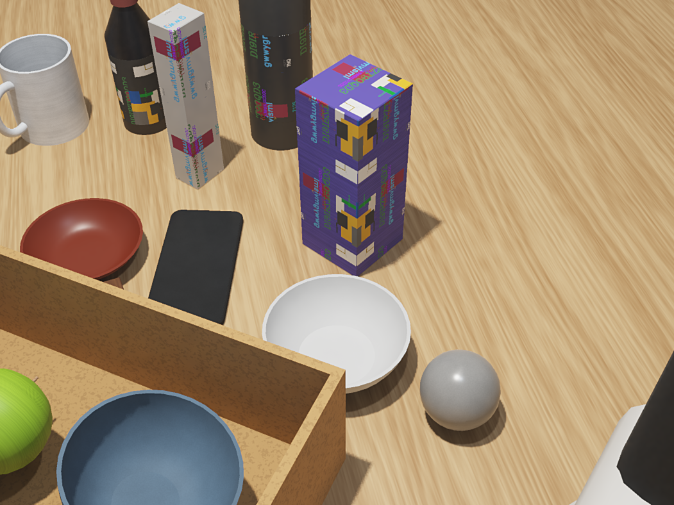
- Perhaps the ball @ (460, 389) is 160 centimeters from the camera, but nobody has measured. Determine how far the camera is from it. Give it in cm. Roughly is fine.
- Approximately 68 centimeters.
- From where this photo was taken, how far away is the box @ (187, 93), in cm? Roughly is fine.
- Approximately 86 centimeters.
